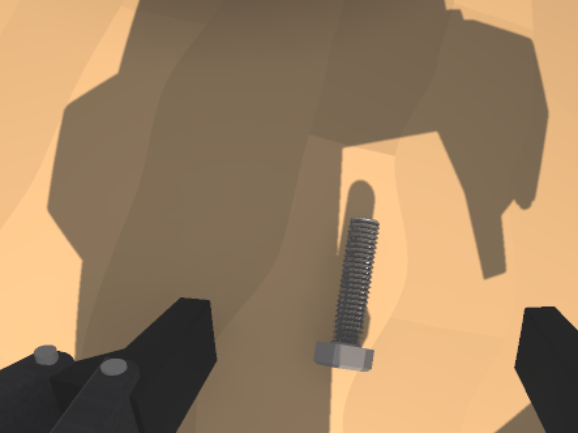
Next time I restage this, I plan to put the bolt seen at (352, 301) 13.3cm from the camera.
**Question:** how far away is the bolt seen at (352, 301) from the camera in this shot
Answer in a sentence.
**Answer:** It's roughly 10.8cm from the lens.

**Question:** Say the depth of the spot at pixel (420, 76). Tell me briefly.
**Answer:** Depth: 13.7cm.

